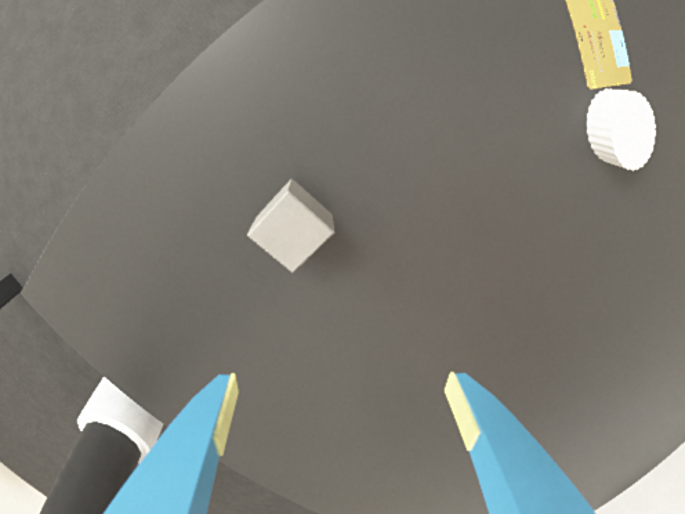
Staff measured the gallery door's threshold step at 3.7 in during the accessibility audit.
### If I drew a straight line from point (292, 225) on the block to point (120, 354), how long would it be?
8 in.

